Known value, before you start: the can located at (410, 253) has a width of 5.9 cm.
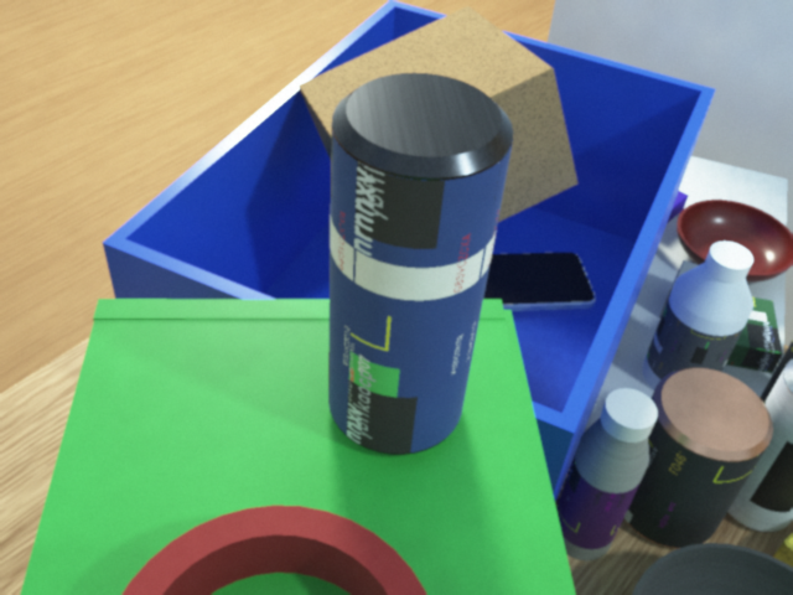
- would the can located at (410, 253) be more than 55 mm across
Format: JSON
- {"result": true}
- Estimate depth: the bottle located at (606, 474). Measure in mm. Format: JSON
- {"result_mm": 592}
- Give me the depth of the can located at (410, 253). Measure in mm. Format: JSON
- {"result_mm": 289}
